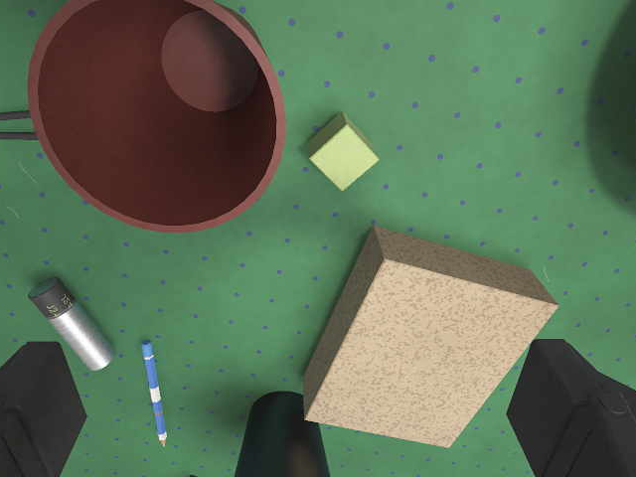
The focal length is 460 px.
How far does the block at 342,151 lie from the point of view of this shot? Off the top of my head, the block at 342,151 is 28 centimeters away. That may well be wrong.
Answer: 23.8 centimeters
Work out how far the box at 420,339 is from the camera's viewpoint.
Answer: 29 centimeters
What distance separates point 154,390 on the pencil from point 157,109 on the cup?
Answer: 22.8 centimeters
